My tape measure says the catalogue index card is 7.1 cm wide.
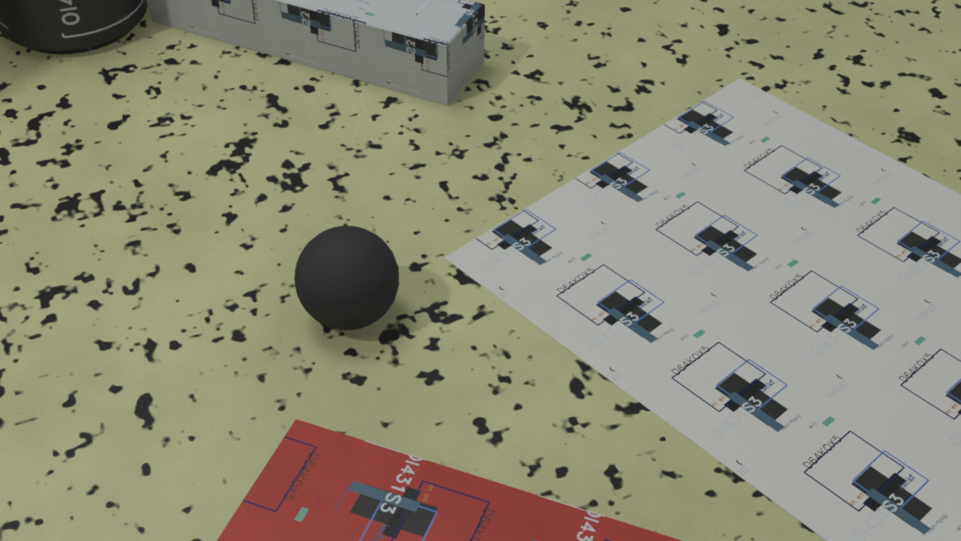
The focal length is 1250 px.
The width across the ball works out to 4.1 cm.
